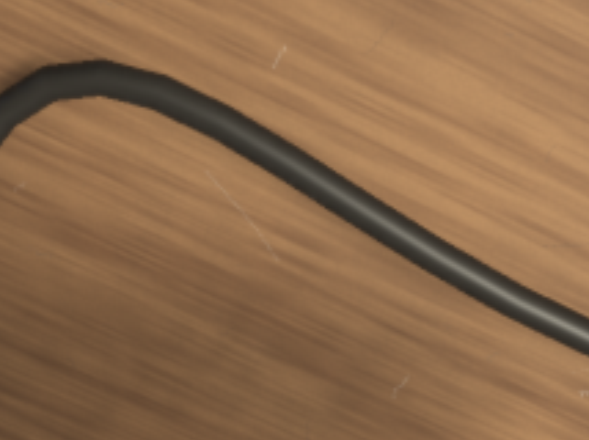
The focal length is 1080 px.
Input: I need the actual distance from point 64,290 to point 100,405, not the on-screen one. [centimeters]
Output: Close to 2.3 centimetres.
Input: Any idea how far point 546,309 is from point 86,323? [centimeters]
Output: Close to 7.9 centimetres.
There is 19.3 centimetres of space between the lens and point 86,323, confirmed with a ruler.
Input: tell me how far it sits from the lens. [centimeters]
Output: From what you told me, 19.3 centimetres.
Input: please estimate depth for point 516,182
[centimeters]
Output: It's 17.7 centimetres away.
